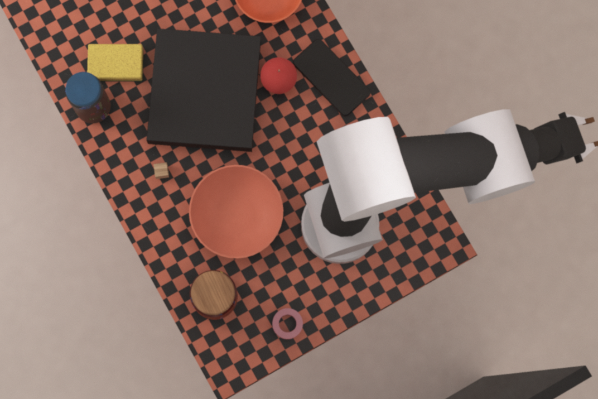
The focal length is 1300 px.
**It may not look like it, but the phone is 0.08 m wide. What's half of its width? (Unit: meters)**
0.04 m.

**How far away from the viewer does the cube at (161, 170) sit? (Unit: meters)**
Roughly 2.69 m.

